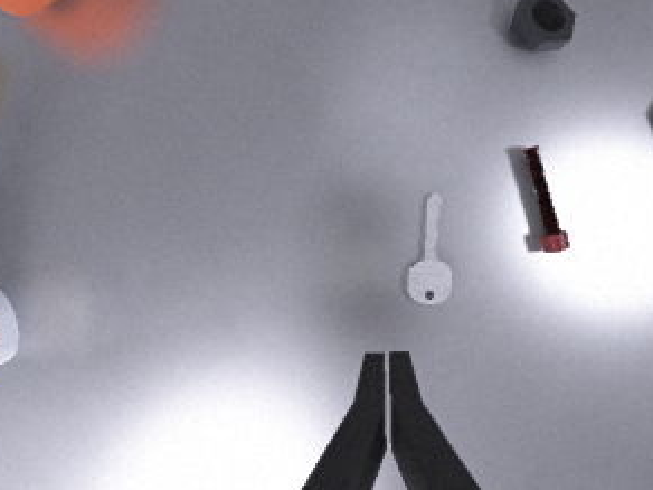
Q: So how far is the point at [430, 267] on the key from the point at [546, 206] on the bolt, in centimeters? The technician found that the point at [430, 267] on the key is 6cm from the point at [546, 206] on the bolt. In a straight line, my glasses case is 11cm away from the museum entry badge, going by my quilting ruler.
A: I get 6 cm.
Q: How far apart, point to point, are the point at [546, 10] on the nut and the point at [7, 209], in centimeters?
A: 31.1 cm
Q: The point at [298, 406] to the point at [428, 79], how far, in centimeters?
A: It comes to 16.6 cm.
